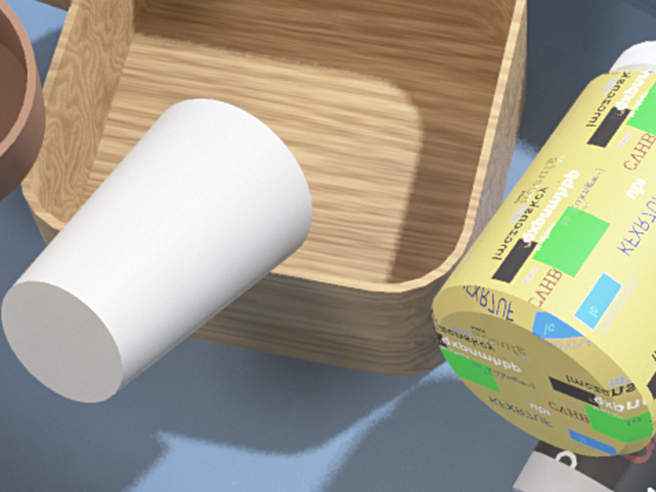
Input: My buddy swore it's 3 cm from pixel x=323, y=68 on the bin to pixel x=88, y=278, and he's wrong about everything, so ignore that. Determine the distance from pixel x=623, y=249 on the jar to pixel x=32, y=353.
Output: They're about 20.8 cm apart.
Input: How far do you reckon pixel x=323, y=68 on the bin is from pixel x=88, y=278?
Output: Just about 25.9 cm.
